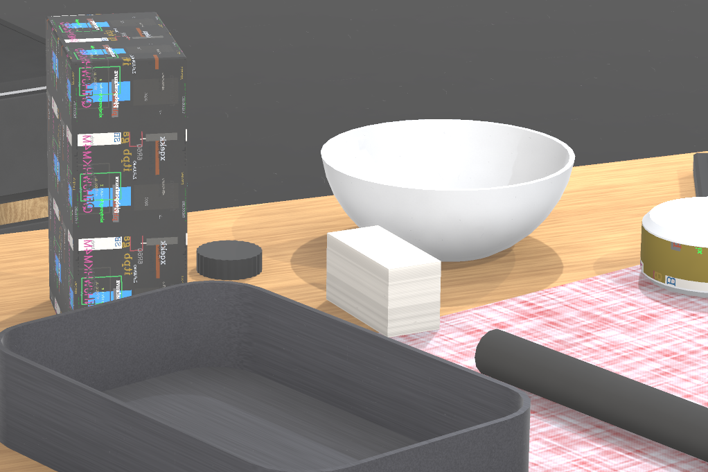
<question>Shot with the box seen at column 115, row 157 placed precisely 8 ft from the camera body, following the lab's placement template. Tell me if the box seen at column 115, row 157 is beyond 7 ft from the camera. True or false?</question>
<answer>True.</answer>
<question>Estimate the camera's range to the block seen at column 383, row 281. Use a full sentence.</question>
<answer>The camera is separated from the block seen at column 383, row 281 by 8 ft.</answer>
